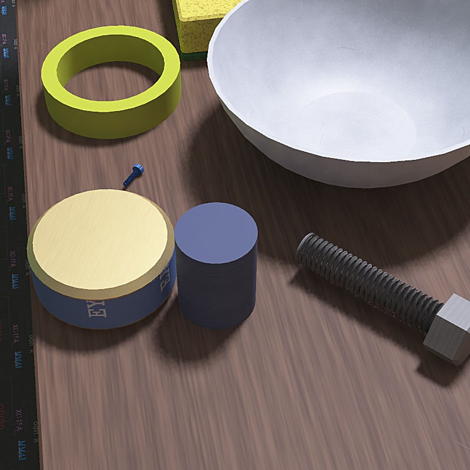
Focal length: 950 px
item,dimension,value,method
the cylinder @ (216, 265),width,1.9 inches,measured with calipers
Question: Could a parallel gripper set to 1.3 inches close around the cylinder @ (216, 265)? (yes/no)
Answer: No.

